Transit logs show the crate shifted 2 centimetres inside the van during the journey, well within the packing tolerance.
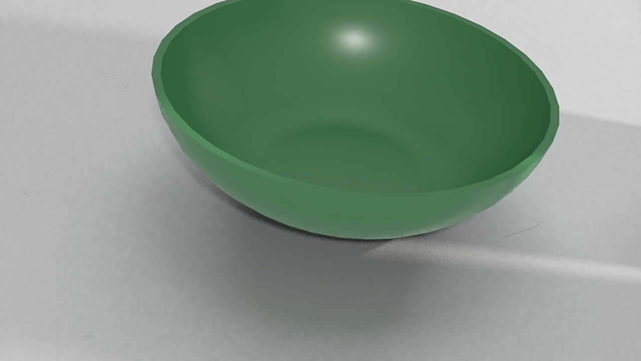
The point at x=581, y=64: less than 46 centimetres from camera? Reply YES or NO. NO.
